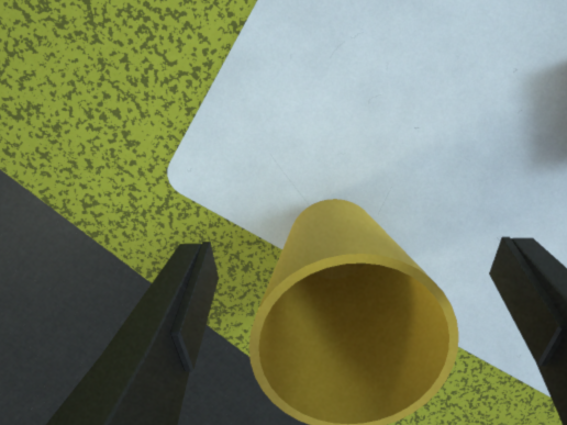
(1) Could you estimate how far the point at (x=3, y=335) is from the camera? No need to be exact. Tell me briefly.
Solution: The point at (x=3, y=335) sits 1.09 m from the camera.
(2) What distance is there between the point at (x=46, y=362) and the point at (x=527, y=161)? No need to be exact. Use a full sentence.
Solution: A straight line from the point at (x=46, y=362) to the point at (x=527, y=161) would be 1.29 m long.
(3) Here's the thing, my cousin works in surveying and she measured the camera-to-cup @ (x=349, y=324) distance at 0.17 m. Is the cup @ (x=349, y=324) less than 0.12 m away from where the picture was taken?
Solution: no
